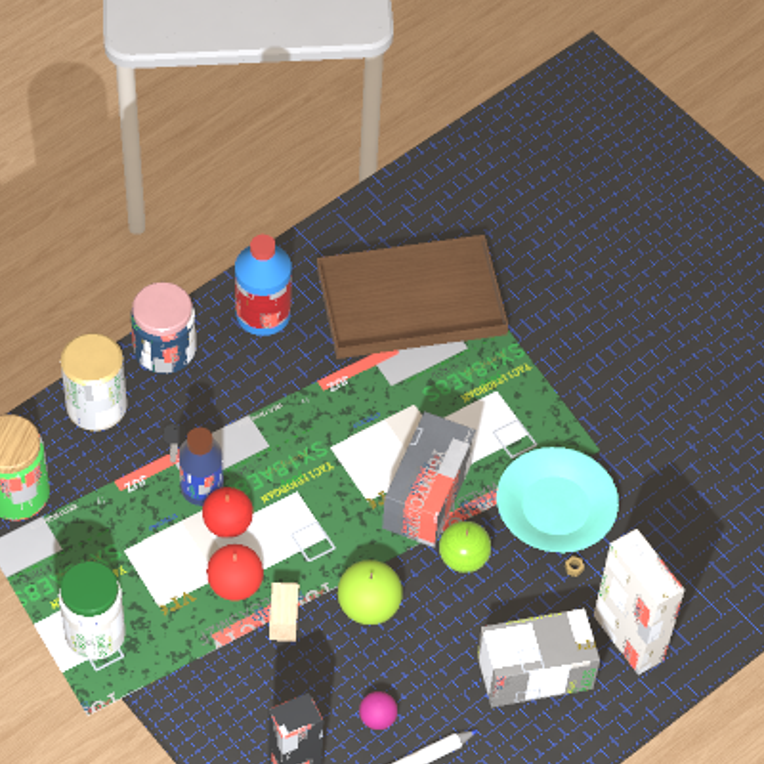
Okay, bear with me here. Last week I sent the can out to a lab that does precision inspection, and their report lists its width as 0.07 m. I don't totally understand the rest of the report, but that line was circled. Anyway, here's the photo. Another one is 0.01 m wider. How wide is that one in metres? That comes to 0.08 m.
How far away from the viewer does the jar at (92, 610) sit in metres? 2.69 m from the camera.
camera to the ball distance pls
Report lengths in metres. Depth: 2.7 m.
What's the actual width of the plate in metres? 0.14 m wide.
